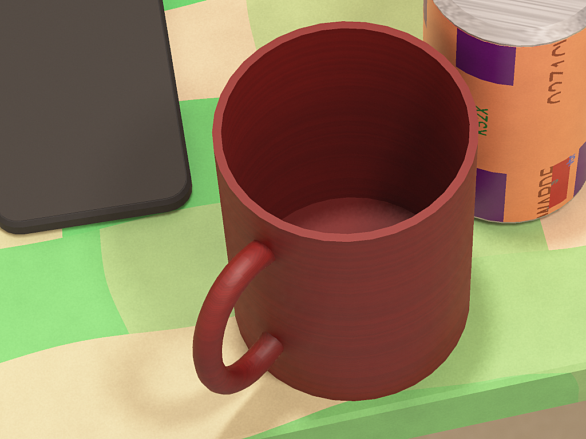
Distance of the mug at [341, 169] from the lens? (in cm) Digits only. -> 83.7
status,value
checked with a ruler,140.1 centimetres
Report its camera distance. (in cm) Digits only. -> 140.1
